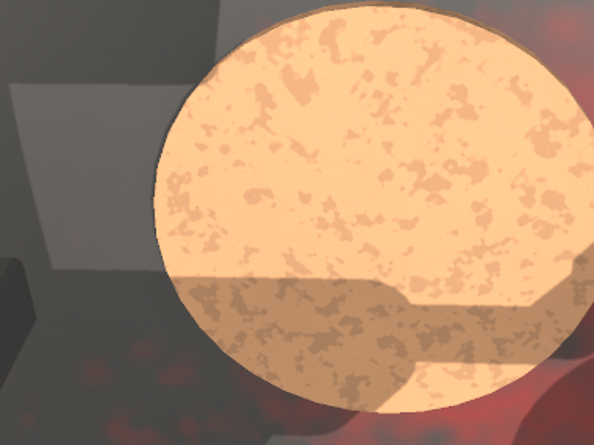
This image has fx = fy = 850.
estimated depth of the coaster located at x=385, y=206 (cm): 15.8
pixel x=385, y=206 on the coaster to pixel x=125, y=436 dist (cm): 8.7
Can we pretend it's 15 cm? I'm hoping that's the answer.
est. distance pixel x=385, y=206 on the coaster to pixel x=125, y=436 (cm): 8.7
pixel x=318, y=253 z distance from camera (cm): 16.4
